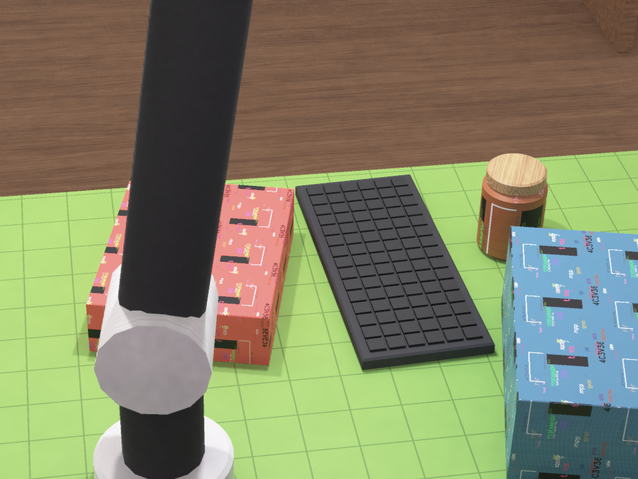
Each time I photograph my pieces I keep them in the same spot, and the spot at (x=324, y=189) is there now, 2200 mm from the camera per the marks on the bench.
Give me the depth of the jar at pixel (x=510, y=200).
The camera is 2044 mm from the jar at pixel (x=510, y=200).
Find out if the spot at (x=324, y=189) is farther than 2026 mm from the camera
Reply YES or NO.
YES
